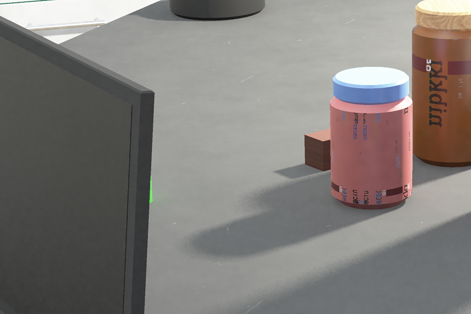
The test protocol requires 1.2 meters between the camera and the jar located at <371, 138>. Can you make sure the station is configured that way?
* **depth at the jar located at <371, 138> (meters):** 1.3
